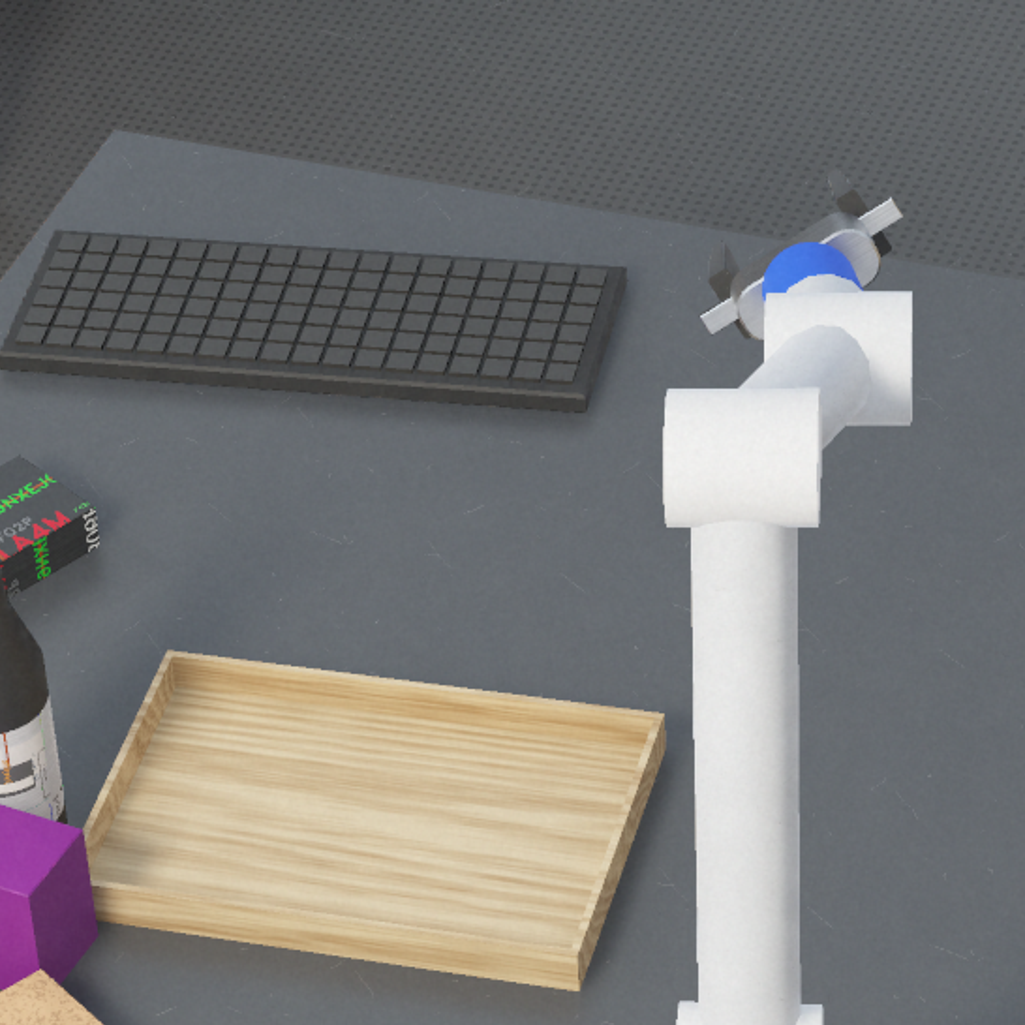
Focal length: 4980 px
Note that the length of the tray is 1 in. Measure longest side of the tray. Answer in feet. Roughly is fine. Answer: Roughly 1ft. The 1 in figure must have the wrong number or unit.
